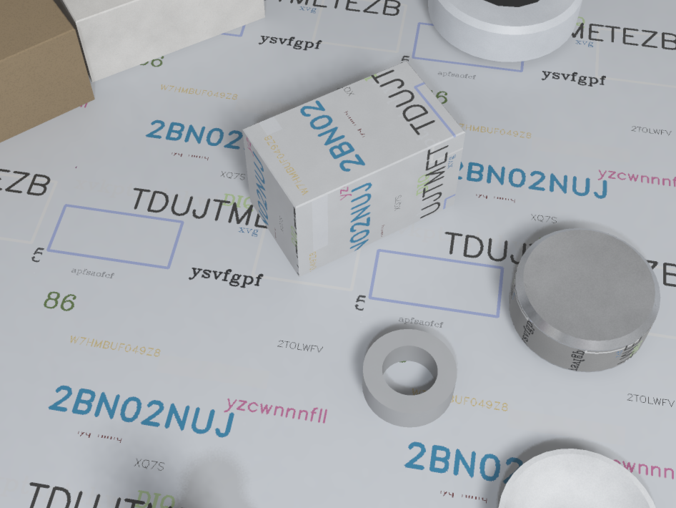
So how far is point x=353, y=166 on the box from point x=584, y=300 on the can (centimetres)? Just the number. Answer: 15.5
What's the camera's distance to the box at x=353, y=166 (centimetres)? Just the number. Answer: 60.2
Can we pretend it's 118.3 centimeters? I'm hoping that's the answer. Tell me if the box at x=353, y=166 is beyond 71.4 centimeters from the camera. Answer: No
